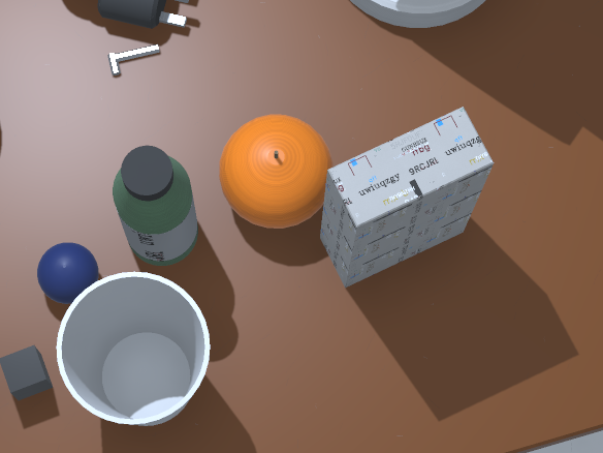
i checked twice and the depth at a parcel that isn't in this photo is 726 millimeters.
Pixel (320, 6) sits 1185 millimeters from the camera.
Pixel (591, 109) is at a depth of 1170 millimeters.
